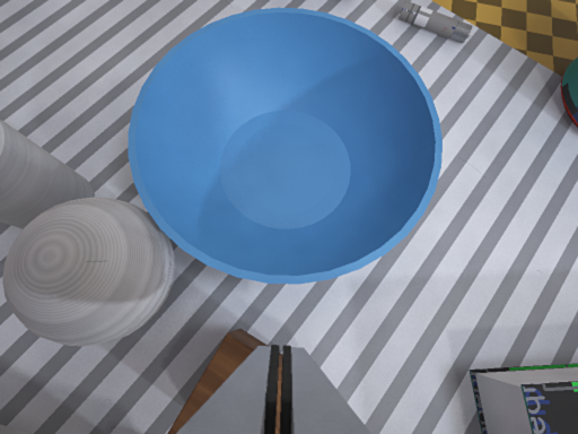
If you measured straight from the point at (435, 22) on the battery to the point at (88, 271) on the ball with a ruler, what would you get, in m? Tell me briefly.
Roughly 0.227 m in a straight line.
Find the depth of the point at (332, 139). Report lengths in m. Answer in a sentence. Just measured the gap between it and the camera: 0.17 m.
That's 0.17 m.
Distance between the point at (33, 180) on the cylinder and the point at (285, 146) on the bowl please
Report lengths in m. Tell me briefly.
Straight line: 0.11 m.
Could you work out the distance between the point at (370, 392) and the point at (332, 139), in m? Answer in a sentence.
It comes to 0.124 m.
